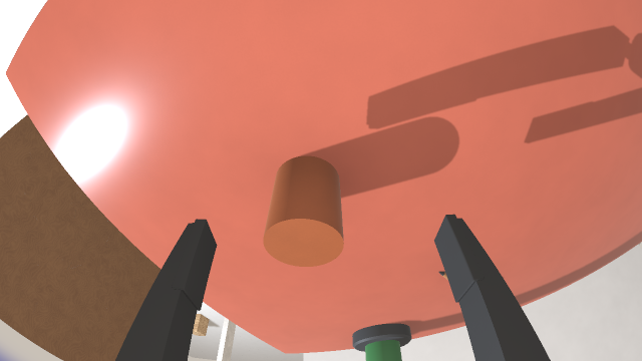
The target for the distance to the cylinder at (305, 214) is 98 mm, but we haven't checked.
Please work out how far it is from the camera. Close to 123 mm.
